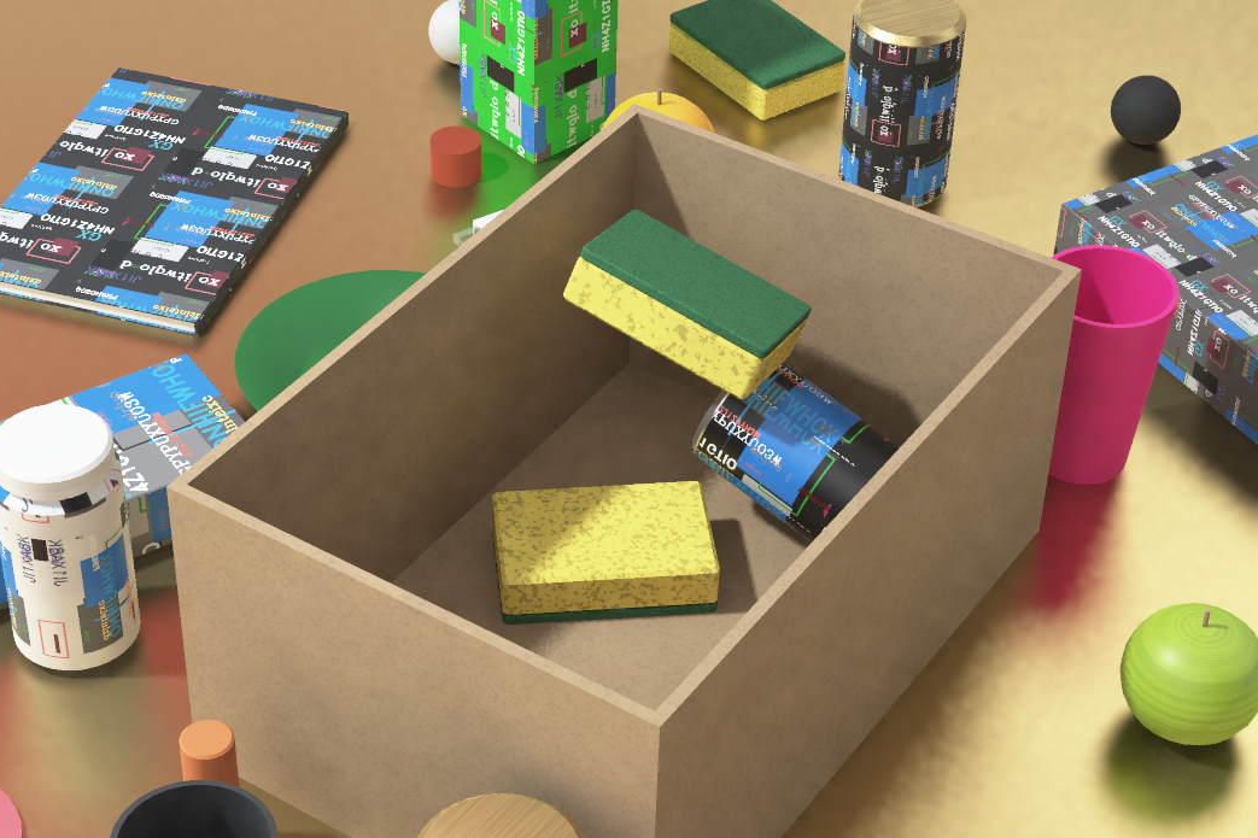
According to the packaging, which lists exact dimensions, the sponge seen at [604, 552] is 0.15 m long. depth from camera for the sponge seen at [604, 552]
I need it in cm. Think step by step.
True span ~ 15.0 cm (as stated)
Opposite edges: (495, 558), (714, 546)
Span in the image = sqrt((714 - 495)**2 + (558 - 546)**2) = 219 px
Focal length ~ 2770 px
Depth = focal length * true span / span in the image = 2770 * 15.0 / 219 = 189.7 cm
